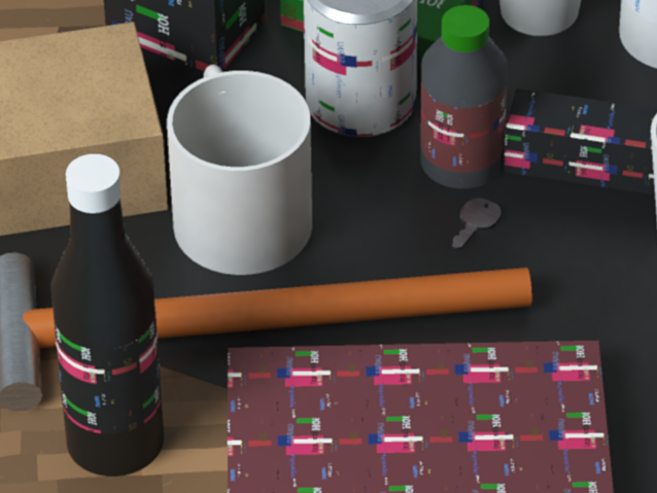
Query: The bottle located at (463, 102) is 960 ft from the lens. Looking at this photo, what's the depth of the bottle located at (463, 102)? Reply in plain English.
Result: 960 ft can't be right. It looks like about 7.2 ft.
